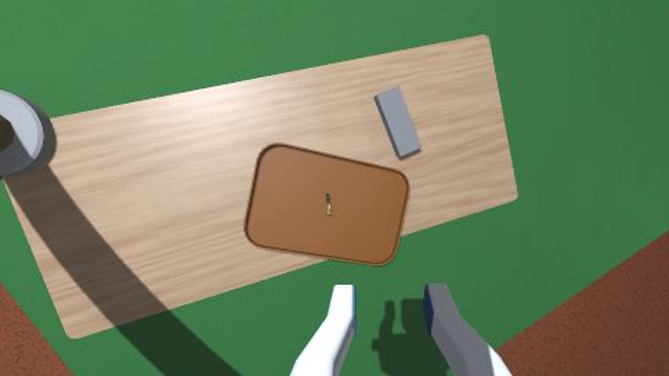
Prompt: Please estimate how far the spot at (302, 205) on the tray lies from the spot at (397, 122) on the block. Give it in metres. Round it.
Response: 0.17 m

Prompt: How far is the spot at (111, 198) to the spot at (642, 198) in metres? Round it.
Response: 0.8 m

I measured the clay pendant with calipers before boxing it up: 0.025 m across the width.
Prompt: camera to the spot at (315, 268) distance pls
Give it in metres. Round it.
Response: 0.45 m

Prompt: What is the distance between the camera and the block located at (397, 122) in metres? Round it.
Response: 0.43 m

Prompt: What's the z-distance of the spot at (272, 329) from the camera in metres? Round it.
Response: 0.44 m

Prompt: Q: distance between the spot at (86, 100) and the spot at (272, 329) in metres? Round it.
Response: 0.35 m

